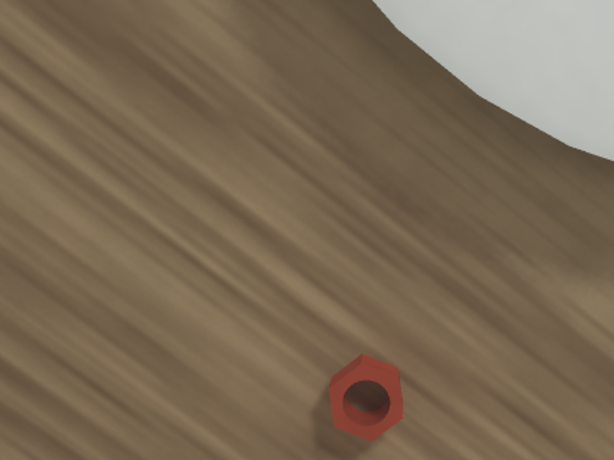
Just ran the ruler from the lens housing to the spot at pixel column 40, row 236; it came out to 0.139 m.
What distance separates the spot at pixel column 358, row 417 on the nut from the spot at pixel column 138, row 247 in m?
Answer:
approx. 0.052 m
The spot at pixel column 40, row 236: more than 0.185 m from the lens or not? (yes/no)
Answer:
no
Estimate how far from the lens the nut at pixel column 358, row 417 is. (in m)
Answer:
approx. 0.133 m
